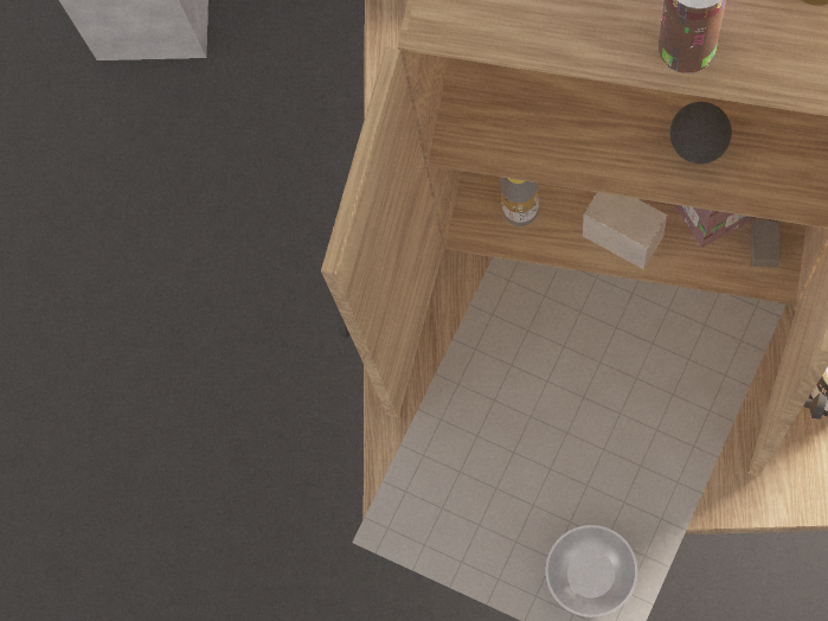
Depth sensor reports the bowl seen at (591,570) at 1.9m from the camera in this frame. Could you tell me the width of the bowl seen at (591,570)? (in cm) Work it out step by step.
Depth ≈ 190.0 cm (as stated)
Opposite edges: (546, 571), (636, 571)
Apparent span = 636 - 546 = 90 px
Focal length ≈ 1600 px
Real span = depth × apparent span / focal length = 190.0 × 90 / 1600 = 10.7 cm
